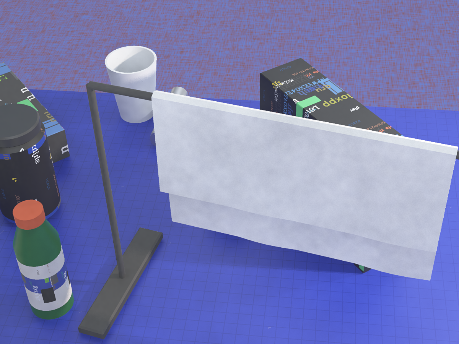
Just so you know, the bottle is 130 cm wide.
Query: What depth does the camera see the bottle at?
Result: Roughly 80.8 cm.
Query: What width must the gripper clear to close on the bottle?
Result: About 4.7 cm, going by the photo. Is 130 cm a typo?
